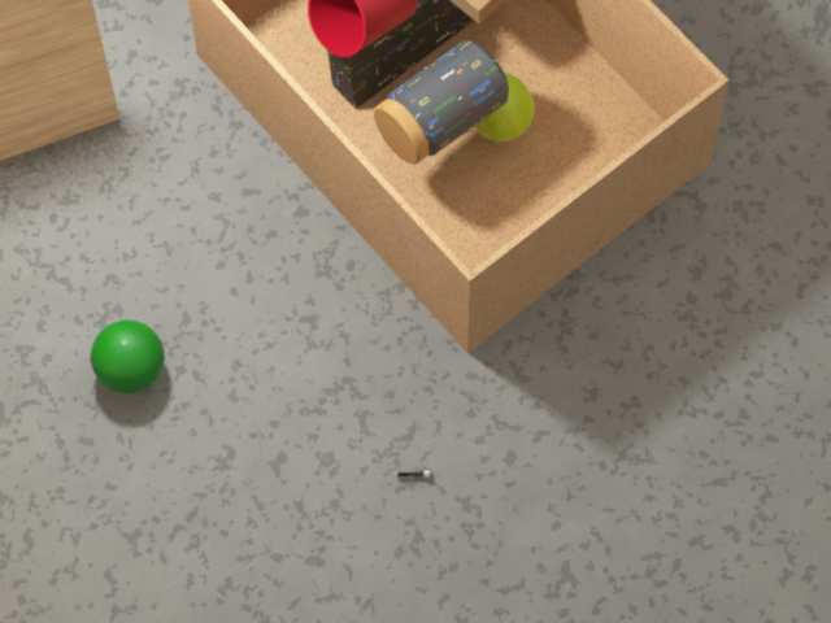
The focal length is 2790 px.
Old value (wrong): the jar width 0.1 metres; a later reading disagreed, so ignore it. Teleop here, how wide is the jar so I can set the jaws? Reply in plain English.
I'd estimate 0.07 metres.
